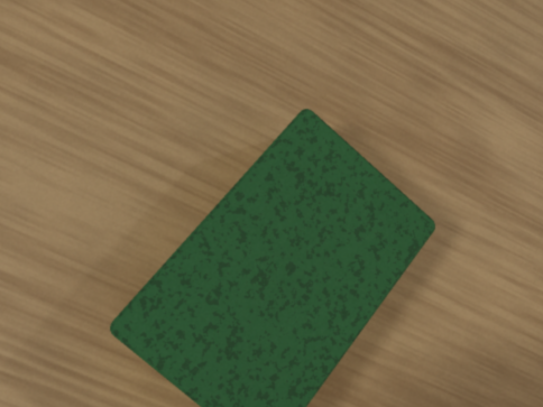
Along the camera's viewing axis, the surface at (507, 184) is 22 centimeters out.
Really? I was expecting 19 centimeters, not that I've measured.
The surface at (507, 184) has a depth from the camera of 22 centimeters.
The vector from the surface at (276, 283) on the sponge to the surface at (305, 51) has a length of 10 centimeters.
